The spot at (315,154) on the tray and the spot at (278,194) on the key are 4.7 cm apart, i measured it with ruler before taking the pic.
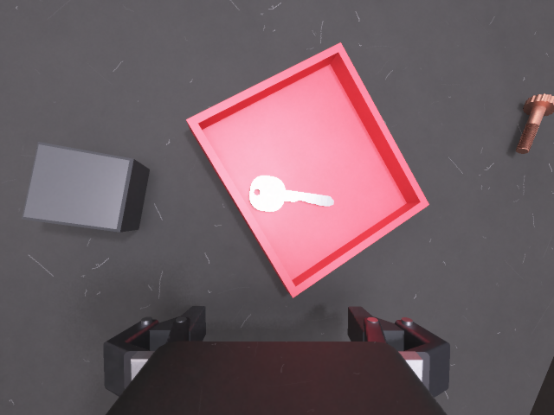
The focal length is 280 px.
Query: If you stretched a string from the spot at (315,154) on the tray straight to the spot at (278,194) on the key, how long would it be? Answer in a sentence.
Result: The segment joining the spot at (315,154) on the tray and the spot at (278,194) on the key has a length of 4.7 cm.
